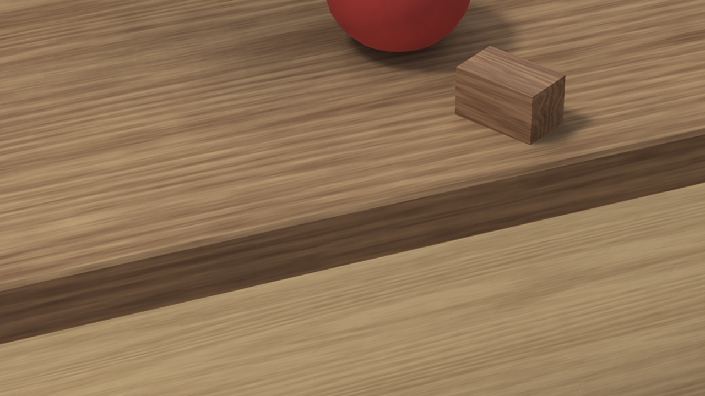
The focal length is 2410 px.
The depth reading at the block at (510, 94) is 42 inches.
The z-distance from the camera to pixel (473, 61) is 43 inches.
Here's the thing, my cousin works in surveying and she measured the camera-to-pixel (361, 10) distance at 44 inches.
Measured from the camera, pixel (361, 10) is 44 inches away.
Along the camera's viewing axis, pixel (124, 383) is 86 inches out.
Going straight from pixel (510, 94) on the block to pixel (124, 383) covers 46 inches.
